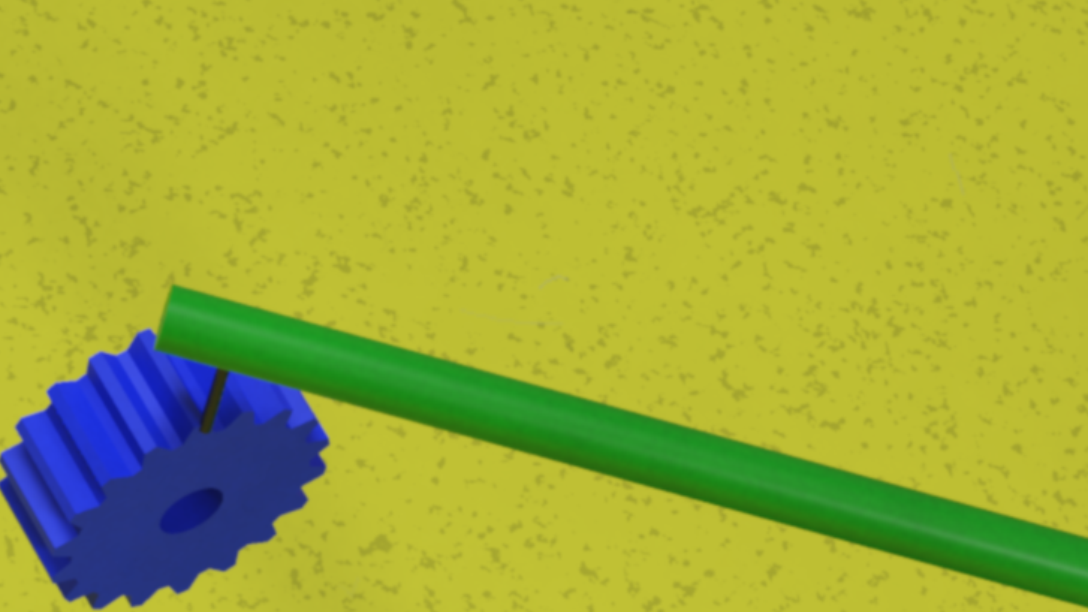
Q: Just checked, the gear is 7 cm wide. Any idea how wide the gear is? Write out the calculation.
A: Physical size ≈ 7.0 cm (from the question)
There's nothing to calculate: the width is 7.0 cm.
